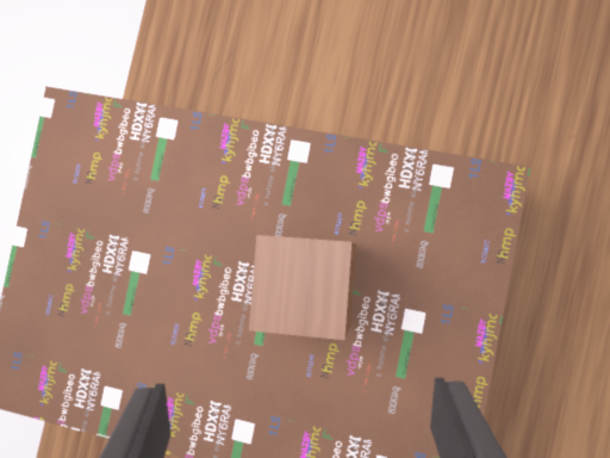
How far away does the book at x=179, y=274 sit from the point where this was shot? Approx. 19.5 centimetres
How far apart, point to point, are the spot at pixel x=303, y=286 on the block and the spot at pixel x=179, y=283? Approx. 5.7 centimetres
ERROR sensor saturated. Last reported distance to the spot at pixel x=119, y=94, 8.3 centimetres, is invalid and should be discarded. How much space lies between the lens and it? Approx. 24.3 centimetres
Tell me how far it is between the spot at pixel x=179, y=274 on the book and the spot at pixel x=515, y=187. Approx. 12.1 centimetres
